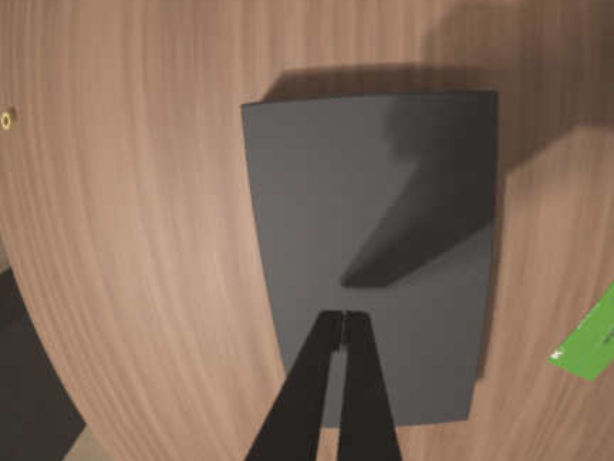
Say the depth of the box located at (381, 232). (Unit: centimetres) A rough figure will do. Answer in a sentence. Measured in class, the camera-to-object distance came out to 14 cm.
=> The stated value is 14 cm.
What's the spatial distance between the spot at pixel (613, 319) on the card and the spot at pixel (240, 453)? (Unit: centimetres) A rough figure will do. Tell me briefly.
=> 28 cm
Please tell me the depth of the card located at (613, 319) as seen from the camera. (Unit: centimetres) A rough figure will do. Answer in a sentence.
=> The camera is 17 cm from the card located at (613, 319).
